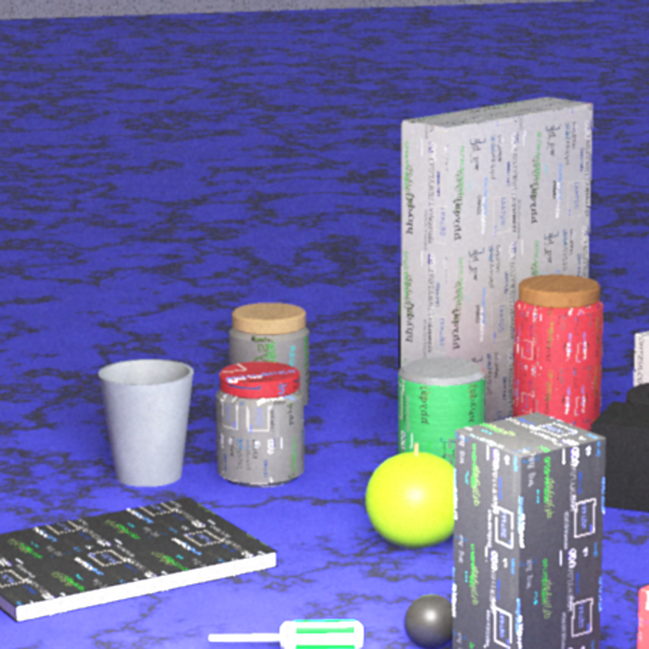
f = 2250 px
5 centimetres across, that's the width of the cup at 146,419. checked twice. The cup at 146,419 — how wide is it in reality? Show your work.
Actual size = 5.0 cm (your figure)
No estimate is needed, so the answer is 5.0 cm.
